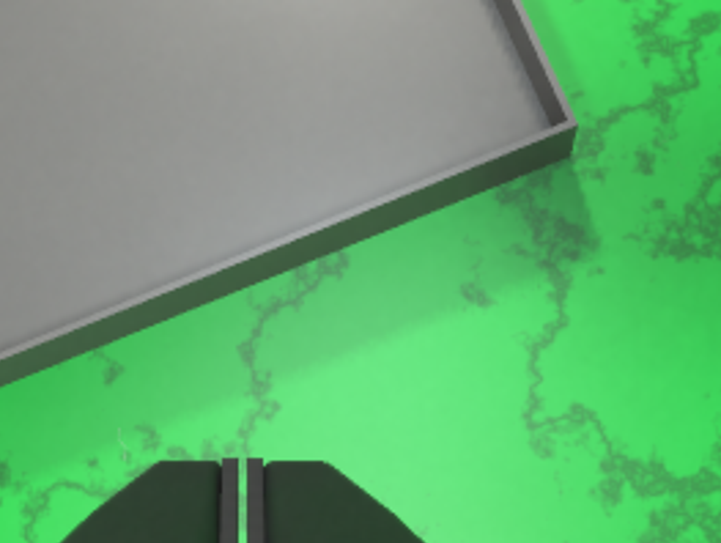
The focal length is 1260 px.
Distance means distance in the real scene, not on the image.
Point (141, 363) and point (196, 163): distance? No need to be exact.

roughly 7 centimetres

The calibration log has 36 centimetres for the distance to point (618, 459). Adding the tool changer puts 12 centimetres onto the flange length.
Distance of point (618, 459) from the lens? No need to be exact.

36 centimetres

